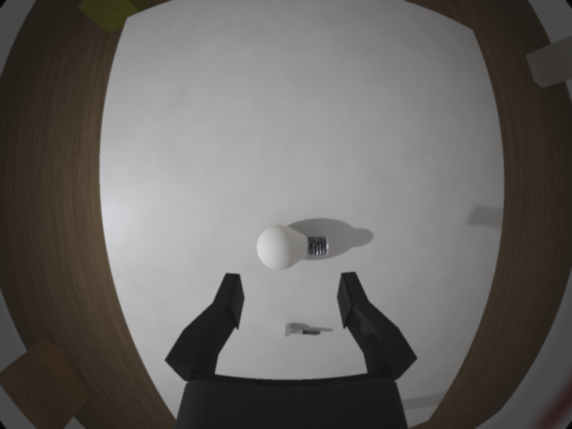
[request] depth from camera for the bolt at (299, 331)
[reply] About 11.8 inches.
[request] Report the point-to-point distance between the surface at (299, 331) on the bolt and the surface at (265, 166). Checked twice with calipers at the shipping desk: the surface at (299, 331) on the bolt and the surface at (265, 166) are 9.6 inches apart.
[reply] 9.6 inches.
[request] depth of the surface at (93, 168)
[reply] About 36.4 inches.
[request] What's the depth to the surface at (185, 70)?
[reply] About 10.2 inches.
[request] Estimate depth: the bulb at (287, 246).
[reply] About 9.4 inches.
